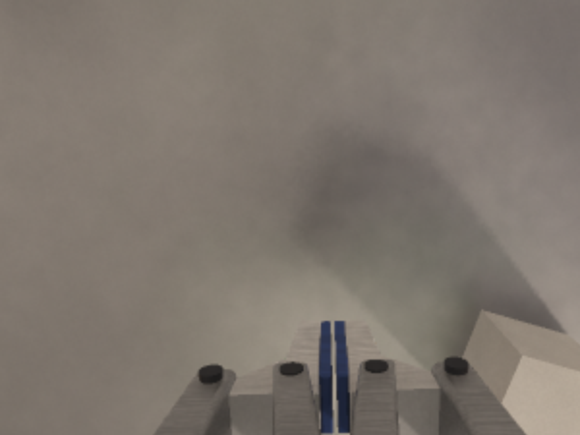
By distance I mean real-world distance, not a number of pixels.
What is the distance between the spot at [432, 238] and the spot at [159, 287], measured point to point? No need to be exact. 9 cm or so.
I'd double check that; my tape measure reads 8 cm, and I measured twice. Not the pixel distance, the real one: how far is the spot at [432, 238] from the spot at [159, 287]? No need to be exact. I get 8 cm.
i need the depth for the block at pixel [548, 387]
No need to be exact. Depth: 11 cm.
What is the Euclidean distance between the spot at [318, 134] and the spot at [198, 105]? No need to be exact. I get 3 cm.
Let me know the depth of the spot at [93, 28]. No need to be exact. Depth: 13 cm.
